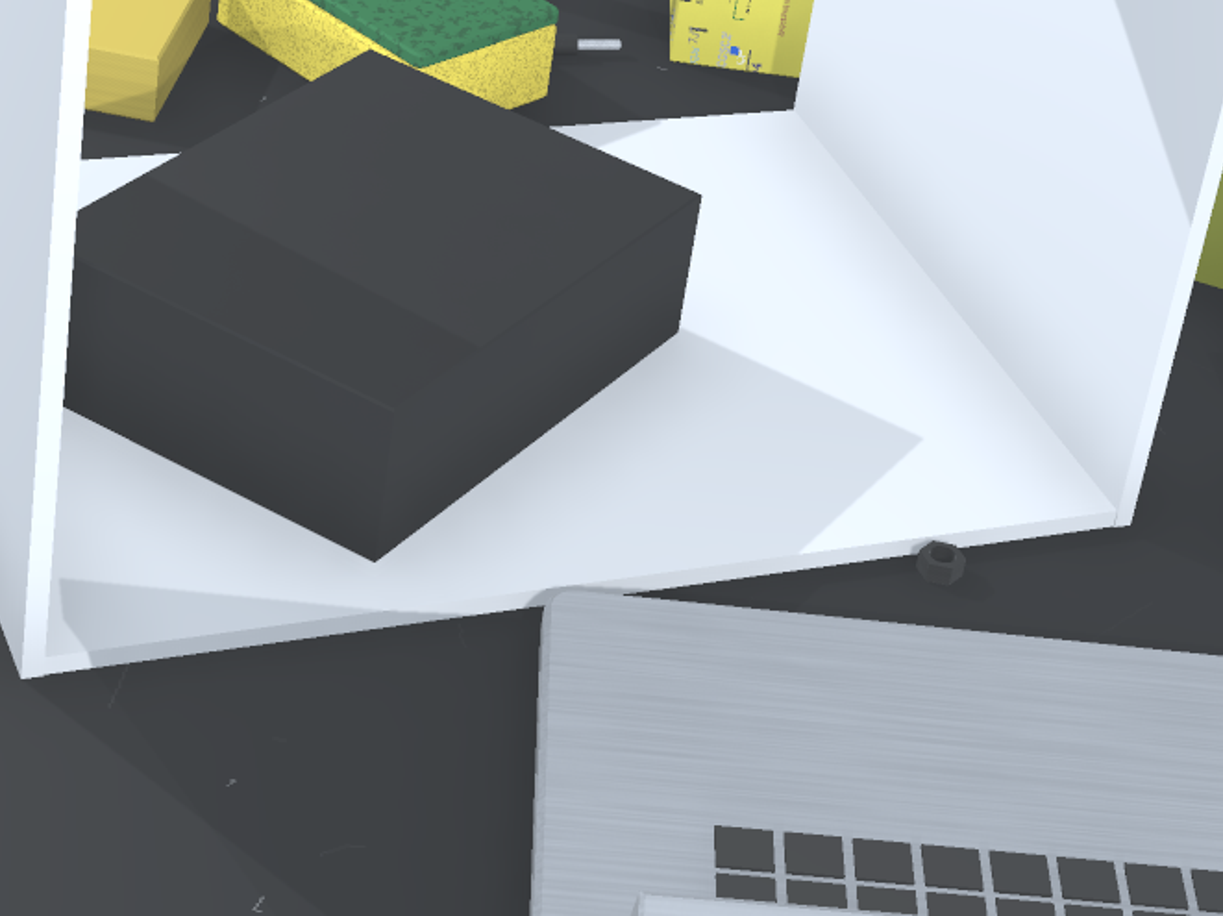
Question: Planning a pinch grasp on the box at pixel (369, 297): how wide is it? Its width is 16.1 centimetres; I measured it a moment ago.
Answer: 16.1 centimetres

